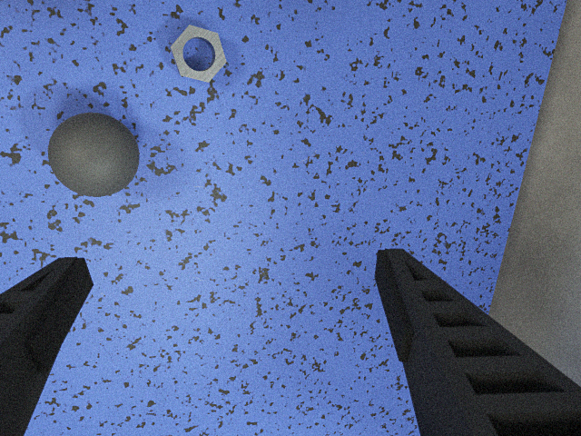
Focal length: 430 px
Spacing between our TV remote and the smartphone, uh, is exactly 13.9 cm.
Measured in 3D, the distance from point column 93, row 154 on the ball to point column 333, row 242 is 16.6 cm.
